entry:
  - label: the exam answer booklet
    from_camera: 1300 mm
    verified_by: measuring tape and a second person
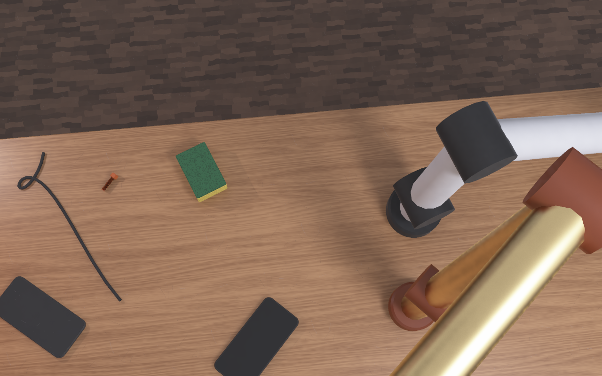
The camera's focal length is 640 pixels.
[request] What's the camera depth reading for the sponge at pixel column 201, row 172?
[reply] 1180 mm
